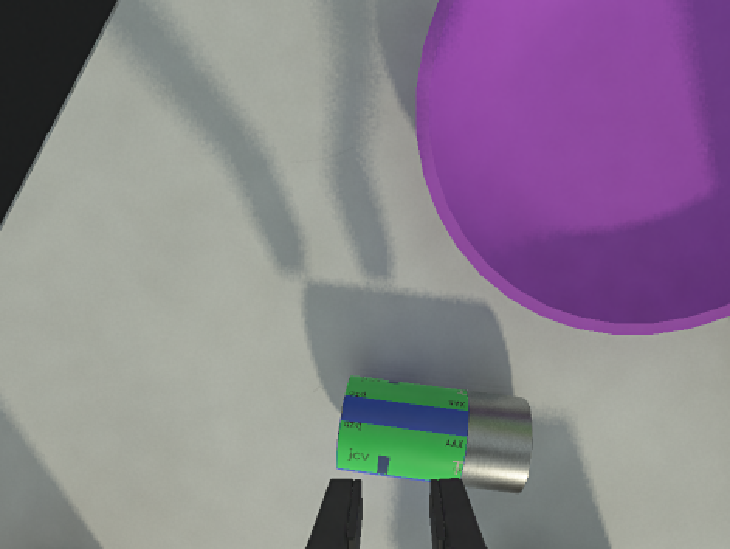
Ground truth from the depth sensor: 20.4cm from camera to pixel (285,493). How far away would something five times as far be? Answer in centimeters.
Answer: 102cm
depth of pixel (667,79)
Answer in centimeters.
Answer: Approx. 15.3cm
